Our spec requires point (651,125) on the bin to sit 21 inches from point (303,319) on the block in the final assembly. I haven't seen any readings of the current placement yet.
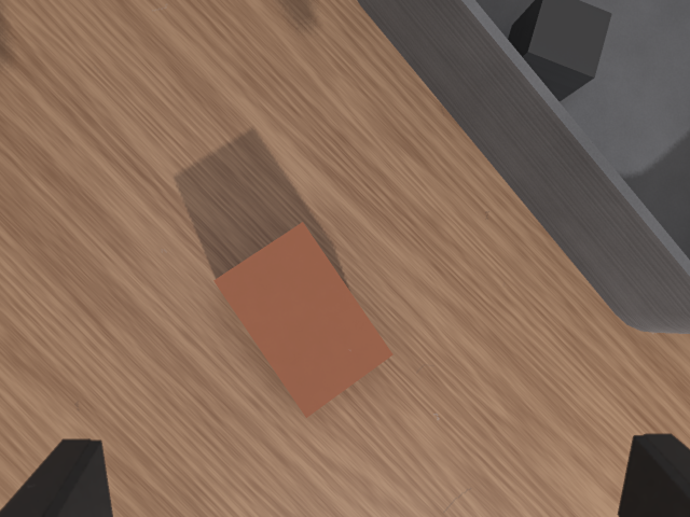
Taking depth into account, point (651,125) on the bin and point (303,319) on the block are 7.7 inches apart.
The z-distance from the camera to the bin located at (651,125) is 10.6 inches.
